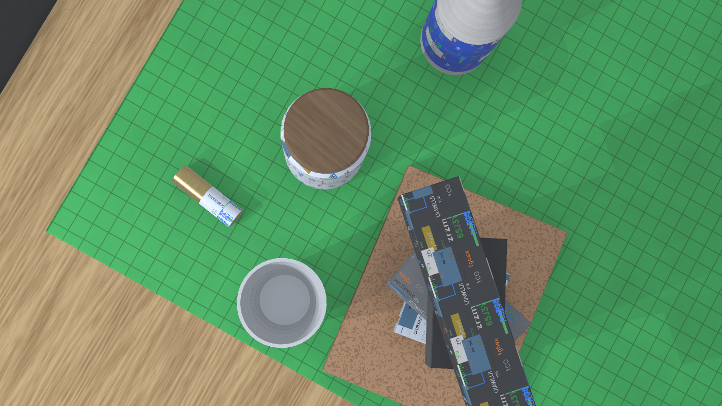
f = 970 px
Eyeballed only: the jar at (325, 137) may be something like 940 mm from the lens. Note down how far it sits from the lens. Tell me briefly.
It's 803 mm away.
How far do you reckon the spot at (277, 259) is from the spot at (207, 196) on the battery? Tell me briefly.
The distance is about 119 mm.
